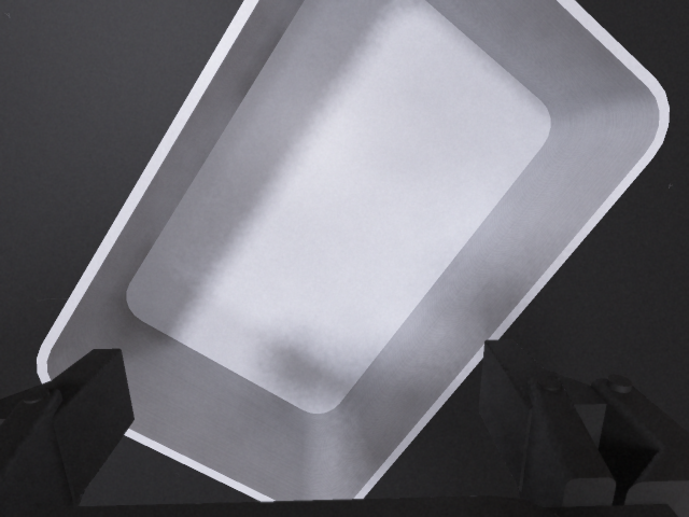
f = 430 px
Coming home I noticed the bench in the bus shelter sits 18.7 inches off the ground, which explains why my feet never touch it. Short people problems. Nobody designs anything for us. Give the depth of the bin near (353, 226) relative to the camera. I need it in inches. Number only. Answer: 9.2
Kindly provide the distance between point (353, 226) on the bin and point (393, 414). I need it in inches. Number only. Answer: 3.8
